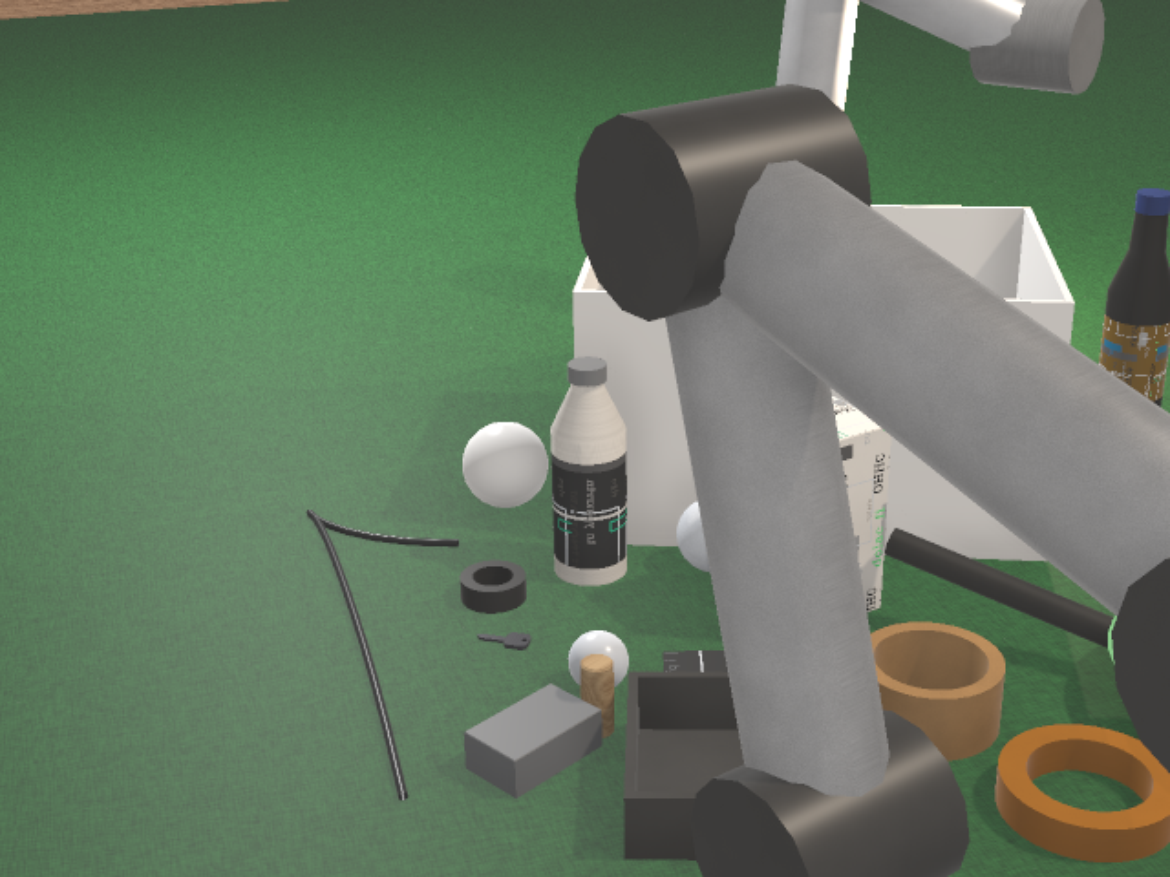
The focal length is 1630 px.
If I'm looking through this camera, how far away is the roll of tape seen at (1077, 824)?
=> 38.1 in
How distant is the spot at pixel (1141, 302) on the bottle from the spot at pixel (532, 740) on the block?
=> 29.5 in
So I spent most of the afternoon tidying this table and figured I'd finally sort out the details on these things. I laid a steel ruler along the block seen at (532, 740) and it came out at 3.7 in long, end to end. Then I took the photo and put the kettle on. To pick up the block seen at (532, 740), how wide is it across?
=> 2.3 in
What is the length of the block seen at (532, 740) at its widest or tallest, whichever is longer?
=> 3.7 in
